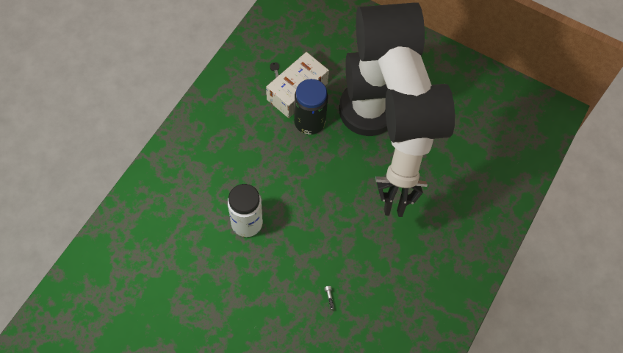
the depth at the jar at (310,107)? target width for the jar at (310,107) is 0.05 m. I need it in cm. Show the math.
True size ≈ 6.7 cm
Edges: (295, 105), (326, 107)
Apparent size = √((326 - 295)² + (107 - 105)²) = 31 px
Focal length ≈ 790 px
Distance from the camera = focal length × true size / apparent size = 790 × 6.7 / 31 = 170.7 cm
